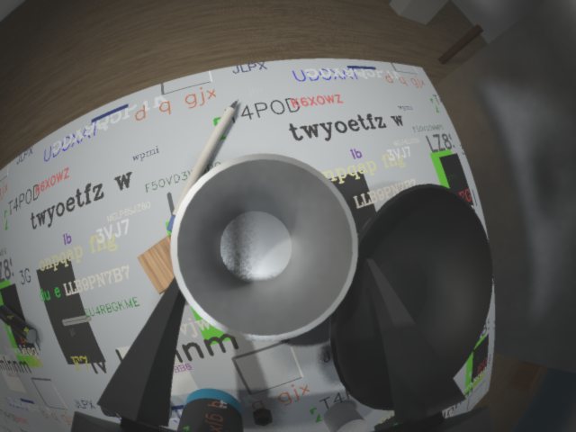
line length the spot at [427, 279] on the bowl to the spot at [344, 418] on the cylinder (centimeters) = 15.9
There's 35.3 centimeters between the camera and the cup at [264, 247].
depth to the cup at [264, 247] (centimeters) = 35.3
